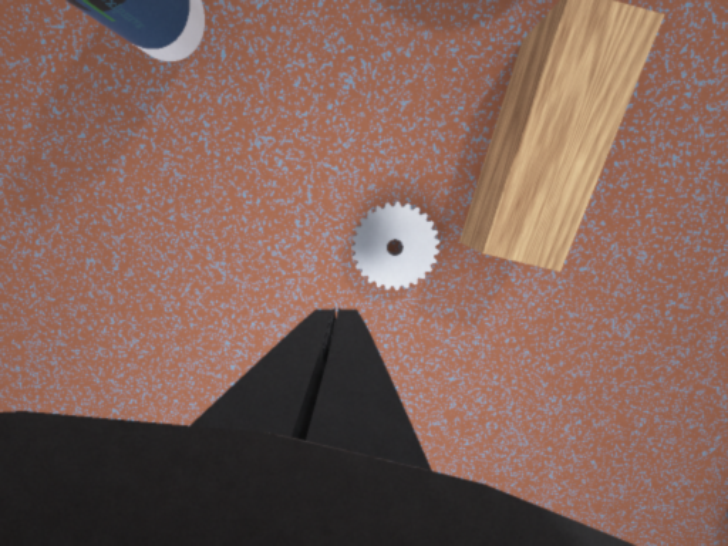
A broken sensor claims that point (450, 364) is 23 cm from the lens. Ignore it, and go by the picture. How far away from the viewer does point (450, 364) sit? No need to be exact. About 22 cm
